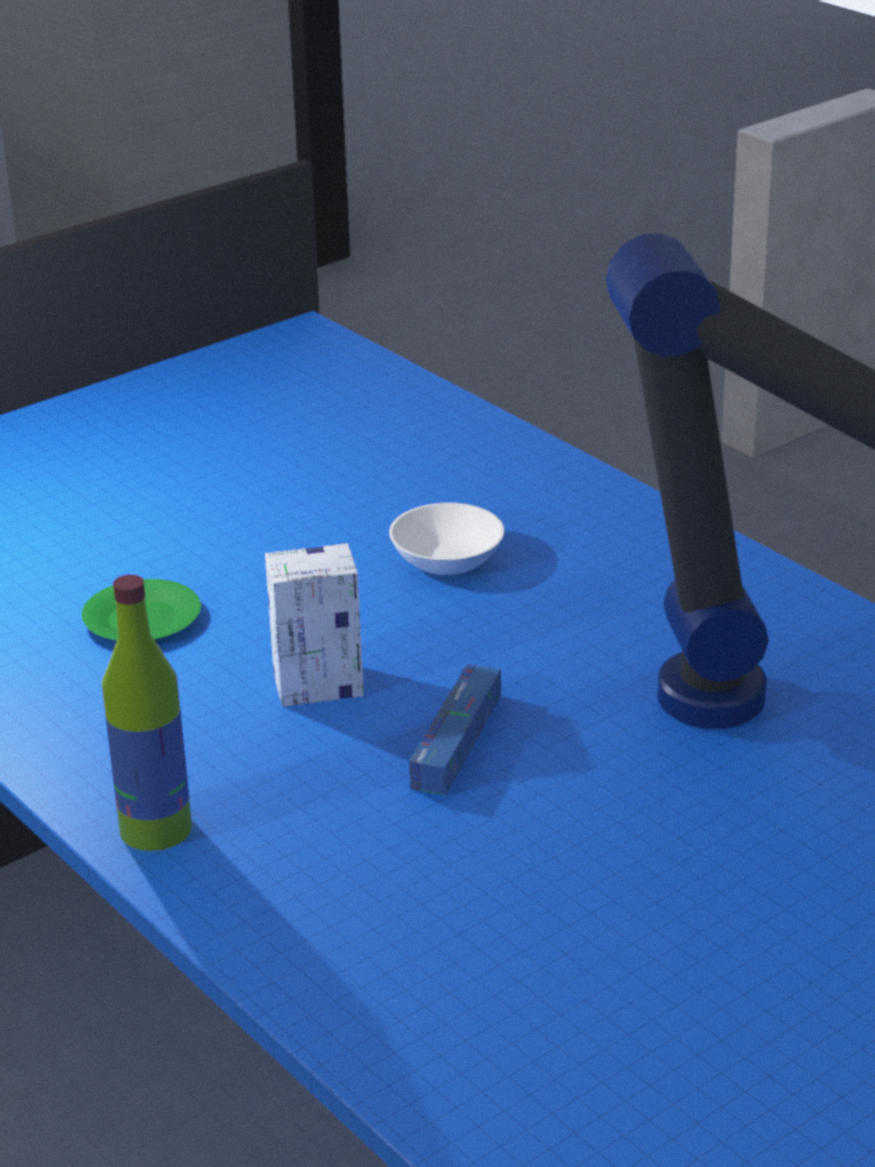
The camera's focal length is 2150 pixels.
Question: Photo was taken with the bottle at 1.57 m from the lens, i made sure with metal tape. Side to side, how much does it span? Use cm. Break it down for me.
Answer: Depth ≈ 157.0 cm (as stated)
Endpoints: (104, 716), (180, 708)
Apparent size = √((180 - 104)² + (716 - 708)²) = 76 px
True size = depth × apparent size / focal length = 157.0 × 76 / 2150 = 5.5 cm
